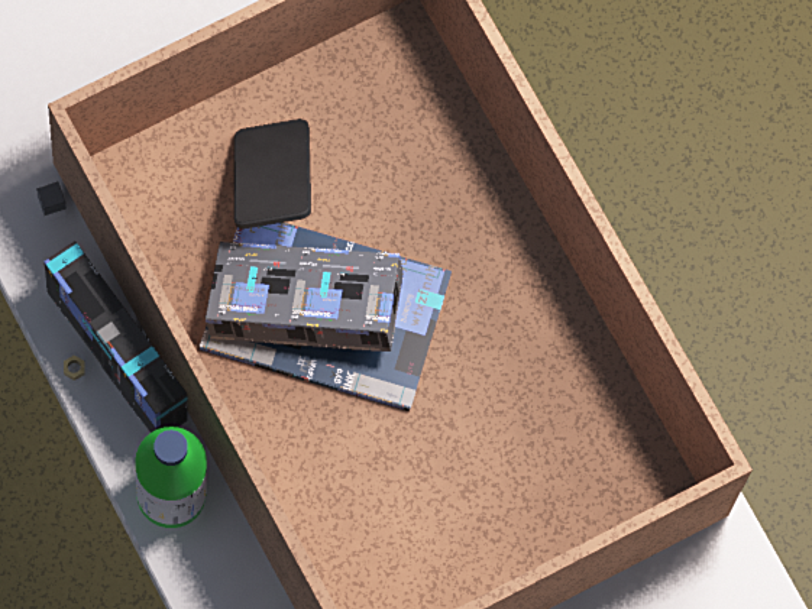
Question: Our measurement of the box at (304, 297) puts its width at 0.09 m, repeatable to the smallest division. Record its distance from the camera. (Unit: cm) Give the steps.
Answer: True size = 9.0 cm (given)
Endpoints: (301, 345), (308, 248)
Apparent size = sqrt((308 - 301)^2 + (345 - 248)^2) = 97 px
Focal length ≈ 4280 px
Depth = focal length * true size / apparent size = 4280 * 9.0 / 97 = 397.1 cm
